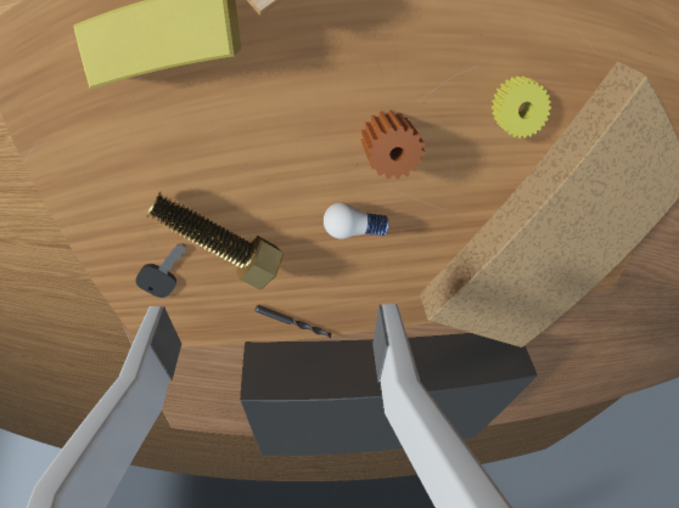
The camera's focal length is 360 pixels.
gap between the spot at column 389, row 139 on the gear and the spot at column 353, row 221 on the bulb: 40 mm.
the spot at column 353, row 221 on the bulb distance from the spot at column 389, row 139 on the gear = 40 mm
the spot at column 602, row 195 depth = 137 mm
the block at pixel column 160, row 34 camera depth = 84 mm
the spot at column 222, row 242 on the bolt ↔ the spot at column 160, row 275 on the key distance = 52 mm
